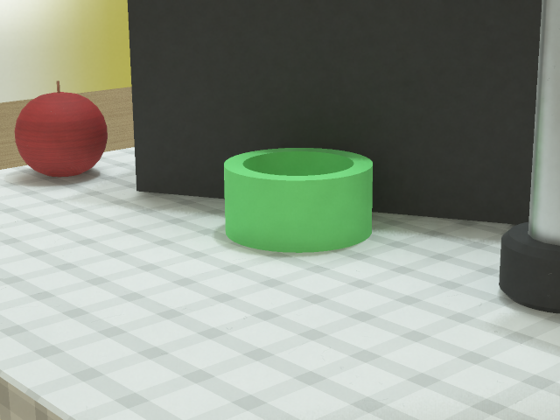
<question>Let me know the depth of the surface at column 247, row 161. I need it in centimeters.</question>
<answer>Approximately 69.4 centimeters.</answer>
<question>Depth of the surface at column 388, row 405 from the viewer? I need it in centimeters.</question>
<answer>Approximately 43.3 centimeters.</answer>
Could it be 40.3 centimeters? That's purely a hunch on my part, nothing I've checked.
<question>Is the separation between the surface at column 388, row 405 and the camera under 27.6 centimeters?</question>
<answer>No.</answer>
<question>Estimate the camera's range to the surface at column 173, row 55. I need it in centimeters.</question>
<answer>Approximately 75.3 centimeters.</answer>
